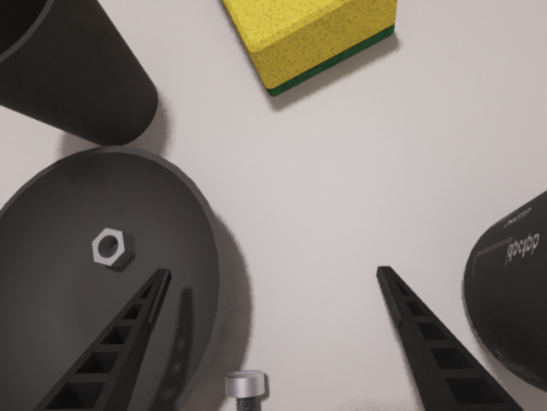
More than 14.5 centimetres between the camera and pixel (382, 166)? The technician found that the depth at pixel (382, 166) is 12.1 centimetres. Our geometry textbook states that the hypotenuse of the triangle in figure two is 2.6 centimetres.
No.
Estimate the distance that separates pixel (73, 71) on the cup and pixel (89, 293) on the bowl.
Approximately 7.7 centimetres.
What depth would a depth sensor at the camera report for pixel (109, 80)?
Approximately 11.9 centimetres.
